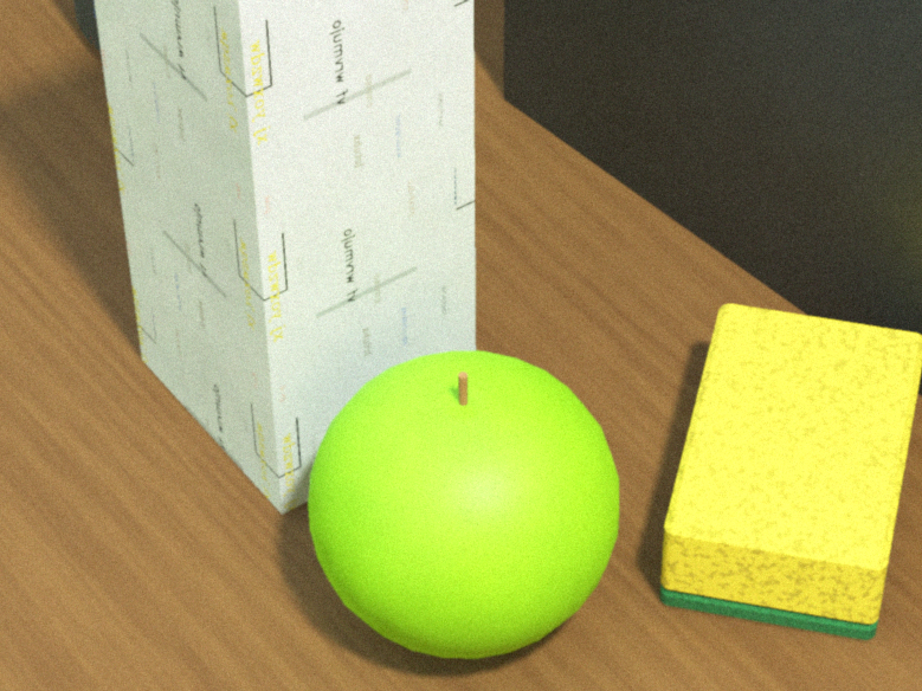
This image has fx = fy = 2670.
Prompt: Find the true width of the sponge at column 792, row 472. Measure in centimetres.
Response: About 6 cm.

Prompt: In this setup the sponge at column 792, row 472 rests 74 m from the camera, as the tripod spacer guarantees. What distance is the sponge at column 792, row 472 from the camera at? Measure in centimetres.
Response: About 74 cm, going by the photo. Is 74 m a typo?

